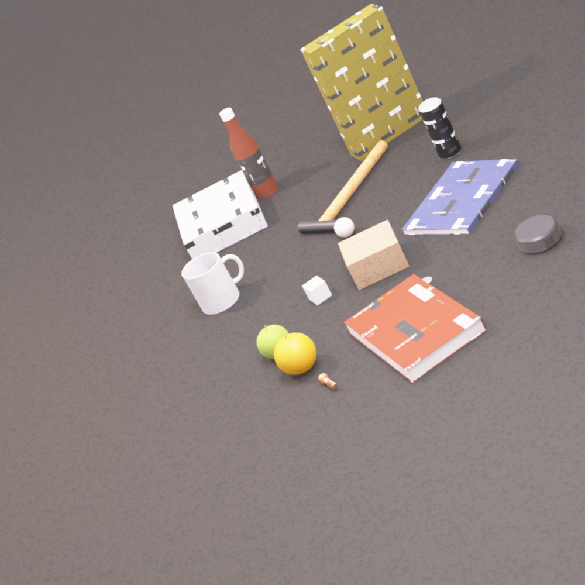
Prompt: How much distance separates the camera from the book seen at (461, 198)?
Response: 9.3 ft

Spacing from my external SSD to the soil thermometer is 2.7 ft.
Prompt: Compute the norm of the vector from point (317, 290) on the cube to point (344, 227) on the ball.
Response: 0.7 ft

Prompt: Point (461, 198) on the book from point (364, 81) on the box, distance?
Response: 1.5 ft

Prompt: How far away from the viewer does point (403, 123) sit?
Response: 10.5 ft

